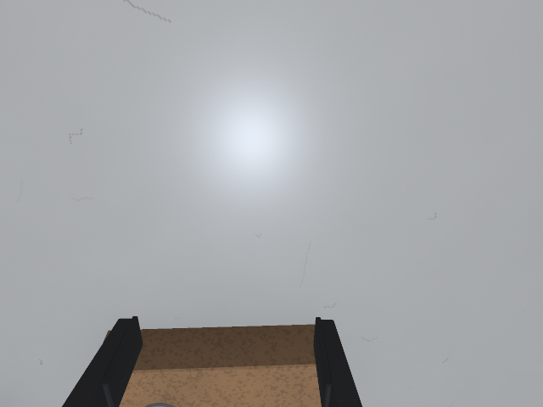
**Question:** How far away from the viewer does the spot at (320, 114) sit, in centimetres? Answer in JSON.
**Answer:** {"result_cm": 14.4}

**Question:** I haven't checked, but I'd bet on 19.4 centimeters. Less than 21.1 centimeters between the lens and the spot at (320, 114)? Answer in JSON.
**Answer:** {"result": true}

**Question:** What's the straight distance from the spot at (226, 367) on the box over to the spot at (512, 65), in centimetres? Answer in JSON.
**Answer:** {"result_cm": 17.2}

